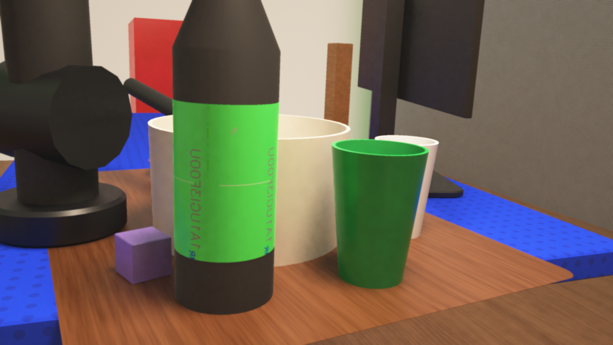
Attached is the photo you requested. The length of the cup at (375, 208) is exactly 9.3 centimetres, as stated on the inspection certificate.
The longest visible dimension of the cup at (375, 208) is 9.3 centimetres.
